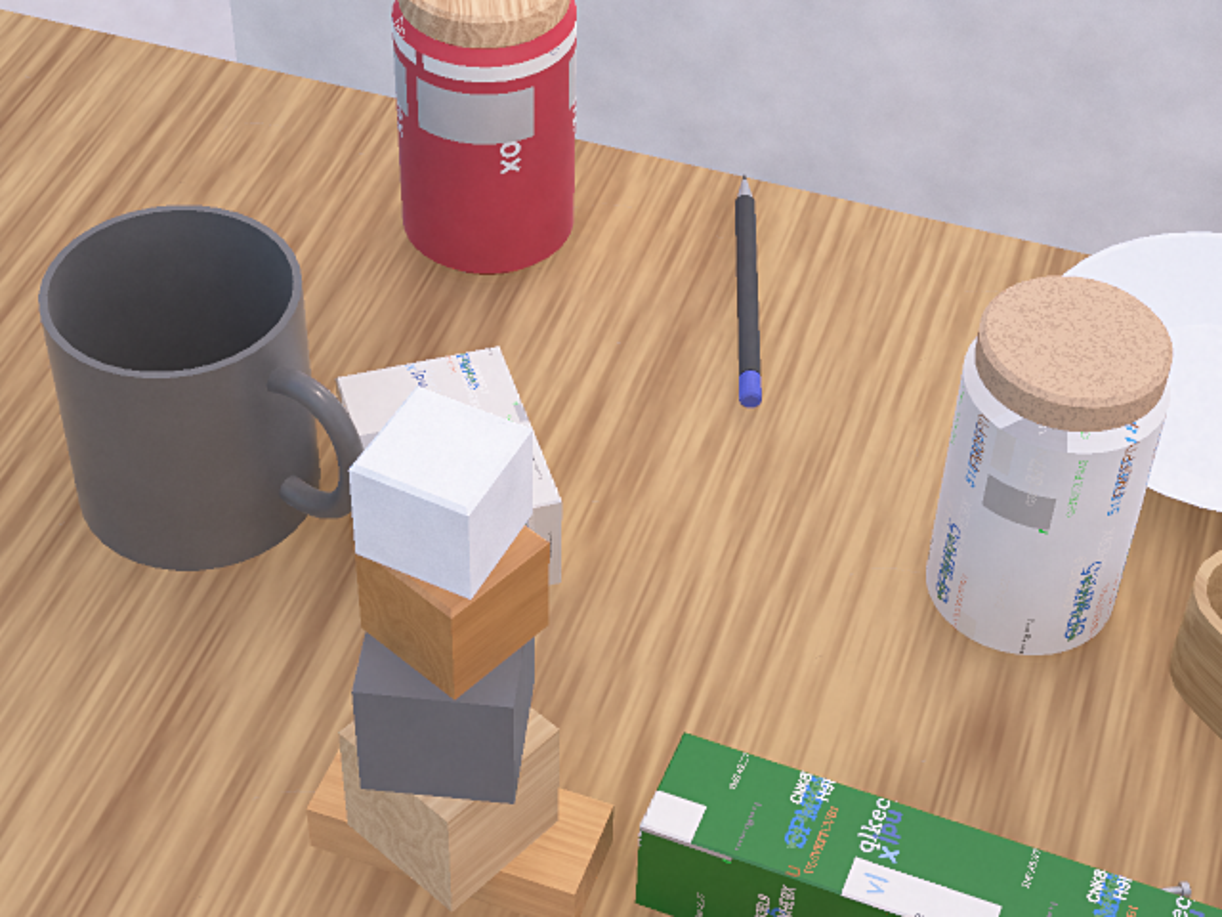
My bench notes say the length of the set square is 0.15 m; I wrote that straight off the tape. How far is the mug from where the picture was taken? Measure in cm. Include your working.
Physical span ≈ 13.2 cm
Edge pixels: (128, 212), (250, 556)
Span in the image = √((250 − 128)² + (556 − 212)²) = 365 px
Focal length ≈ 2290 px
Distance from the camera = focal length × physical span / span in the image = 2290 × 13.2 / 365 = 82.8 cm
